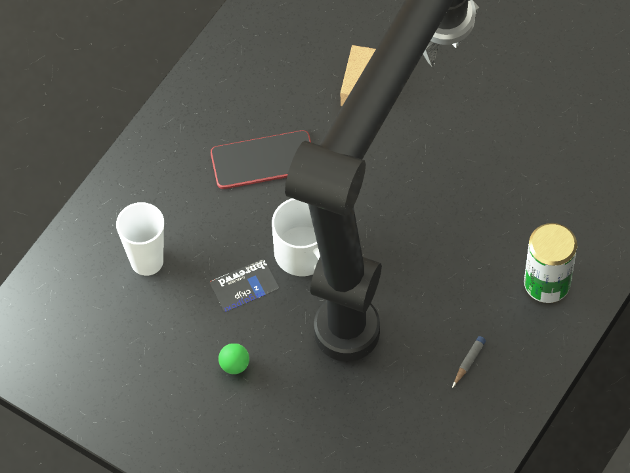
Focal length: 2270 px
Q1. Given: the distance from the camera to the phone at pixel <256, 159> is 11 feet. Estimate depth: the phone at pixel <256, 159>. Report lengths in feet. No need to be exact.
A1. 11

